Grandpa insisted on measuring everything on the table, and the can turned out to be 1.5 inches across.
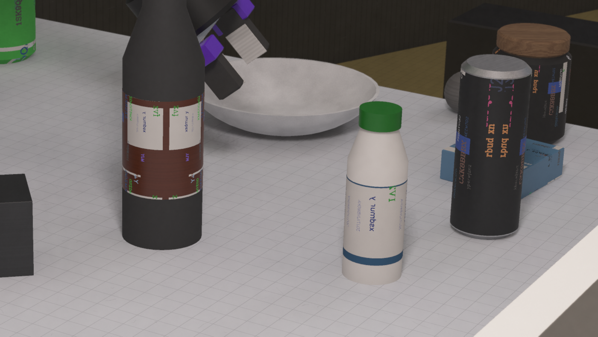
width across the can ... 1.5 inches
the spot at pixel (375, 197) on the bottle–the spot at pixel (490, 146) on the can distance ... 3.6 inches
